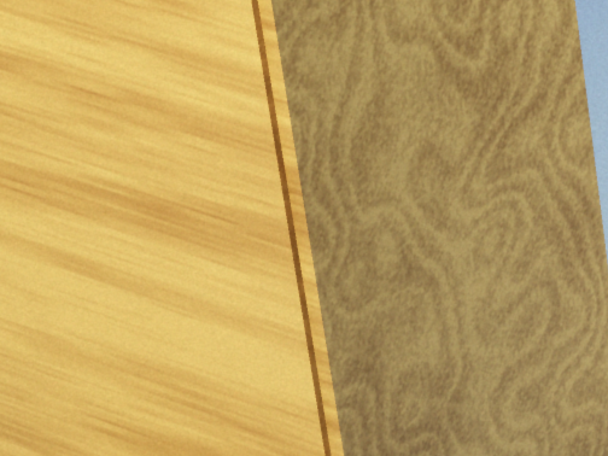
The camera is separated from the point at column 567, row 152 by 2.11 m.
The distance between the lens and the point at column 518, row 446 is 2.14 m.
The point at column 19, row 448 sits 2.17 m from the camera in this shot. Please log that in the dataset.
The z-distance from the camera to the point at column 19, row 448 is 2.17 m.
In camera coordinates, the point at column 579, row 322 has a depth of 2.15 m.
